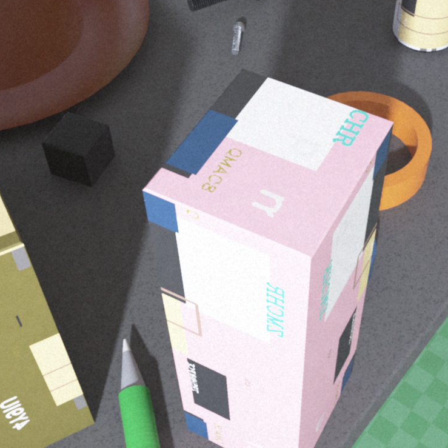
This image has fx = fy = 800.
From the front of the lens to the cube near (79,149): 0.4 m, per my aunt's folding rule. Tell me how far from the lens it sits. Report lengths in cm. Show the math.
Distance from the camera = 40.0 cm (from the question)
Answer: 40.0 cm
